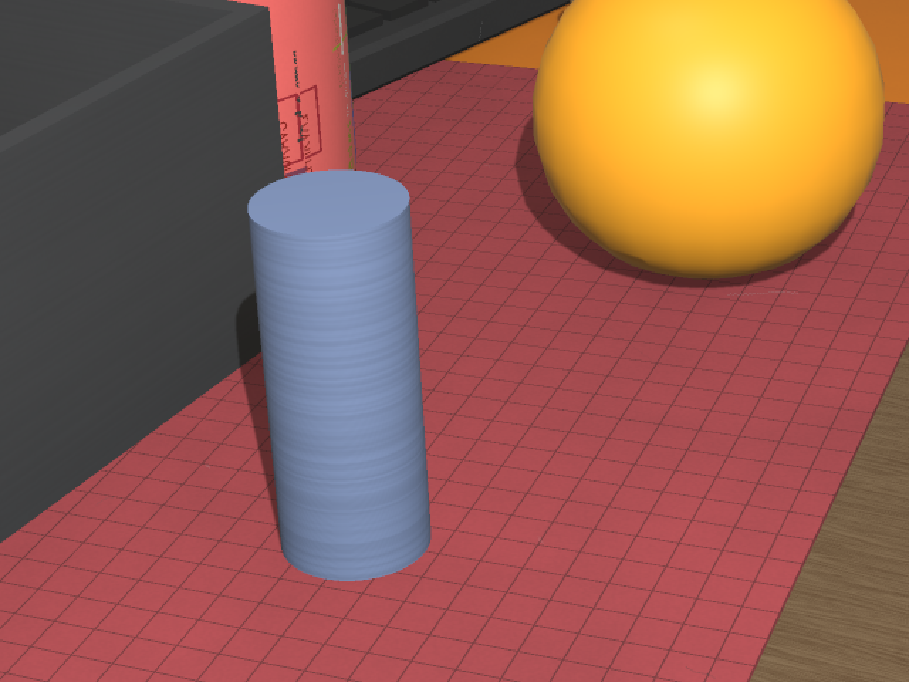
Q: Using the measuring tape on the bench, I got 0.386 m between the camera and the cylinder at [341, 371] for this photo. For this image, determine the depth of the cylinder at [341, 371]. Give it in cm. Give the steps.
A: Depth ≈ 38.6 cm (as stated)
No estimate is needed, so the answer is 38.6 cm.
